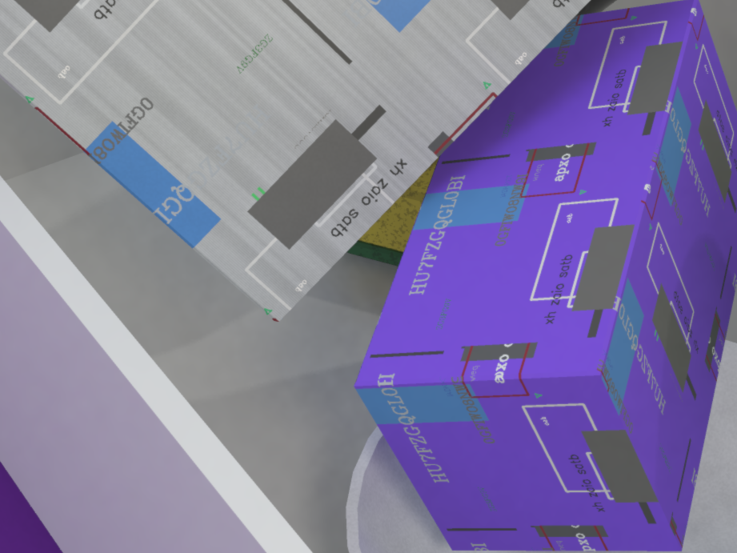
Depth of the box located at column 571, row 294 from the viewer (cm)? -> about 42.2 cm
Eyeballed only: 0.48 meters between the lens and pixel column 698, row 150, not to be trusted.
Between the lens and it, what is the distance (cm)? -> about 47.7 cm
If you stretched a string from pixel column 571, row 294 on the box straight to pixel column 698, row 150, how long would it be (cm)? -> about 7.8 cm
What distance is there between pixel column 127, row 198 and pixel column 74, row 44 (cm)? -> about 19.8 cm
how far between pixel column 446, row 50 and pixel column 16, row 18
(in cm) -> about 10.7 cm
